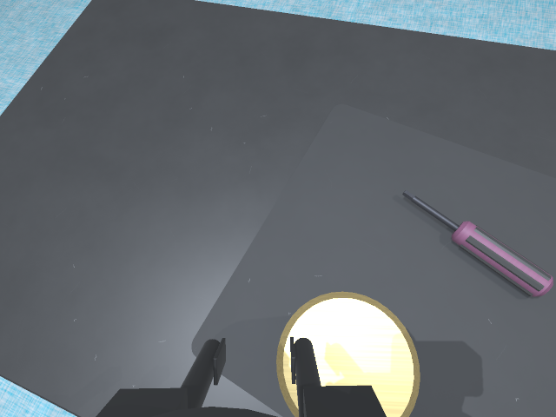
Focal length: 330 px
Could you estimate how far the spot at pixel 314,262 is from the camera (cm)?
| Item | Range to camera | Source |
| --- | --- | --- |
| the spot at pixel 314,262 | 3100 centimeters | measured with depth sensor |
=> About 30.5 centimeters, going by the photo. Is 3100 centimeters a typo?
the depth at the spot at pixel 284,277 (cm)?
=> About 30.2 centimeters from the camera.
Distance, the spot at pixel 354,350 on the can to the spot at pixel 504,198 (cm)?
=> 23.3 centimeters or so.
